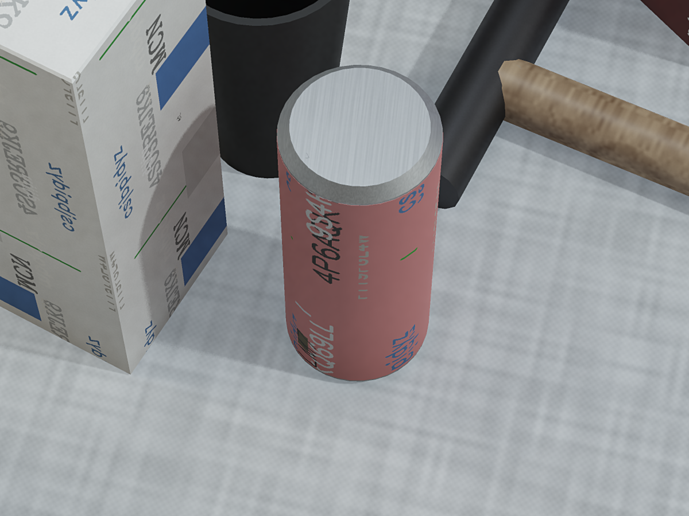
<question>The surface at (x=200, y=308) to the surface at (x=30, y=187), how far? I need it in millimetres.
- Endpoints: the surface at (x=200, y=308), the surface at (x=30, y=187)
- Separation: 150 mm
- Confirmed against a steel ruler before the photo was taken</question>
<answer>150 mm.</answer>
